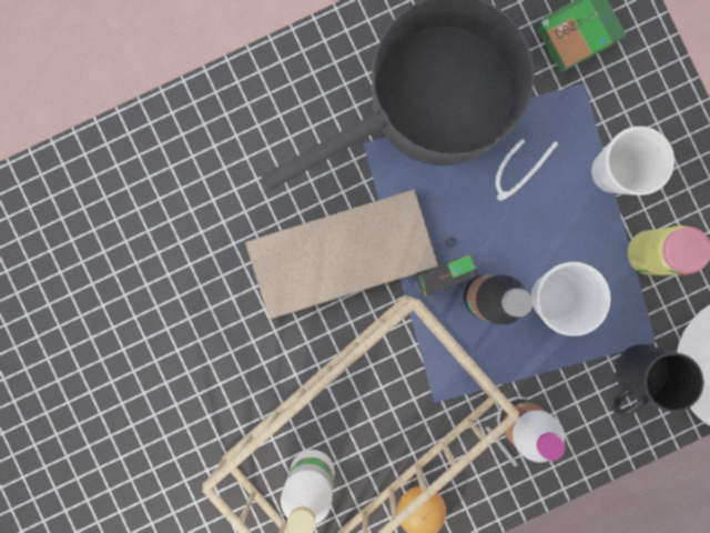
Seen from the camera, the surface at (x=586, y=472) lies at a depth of 111.8 cm.
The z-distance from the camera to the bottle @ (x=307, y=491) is 95 cm.
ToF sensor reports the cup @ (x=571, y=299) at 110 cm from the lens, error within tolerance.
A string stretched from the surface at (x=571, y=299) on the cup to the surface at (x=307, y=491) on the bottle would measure 43.8 cm.
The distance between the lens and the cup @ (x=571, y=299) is 110 cm.
